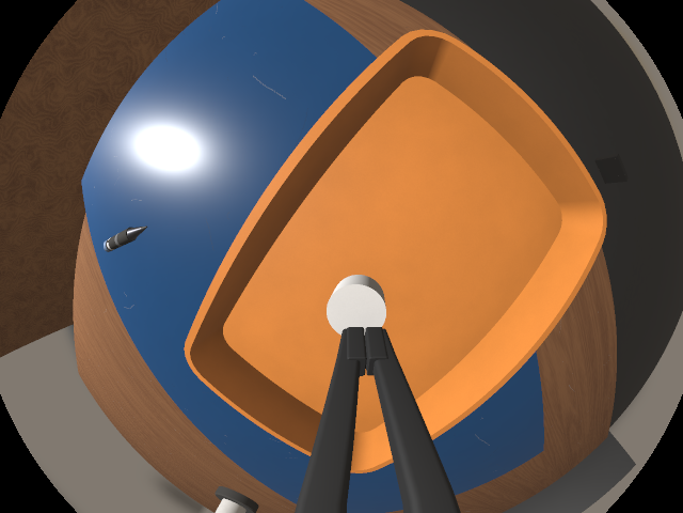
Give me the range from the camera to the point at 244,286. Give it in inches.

5.5 inches

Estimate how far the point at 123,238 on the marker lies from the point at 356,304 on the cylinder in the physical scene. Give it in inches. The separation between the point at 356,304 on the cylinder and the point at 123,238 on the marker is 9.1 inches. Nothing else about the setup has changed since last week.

9.1 inches

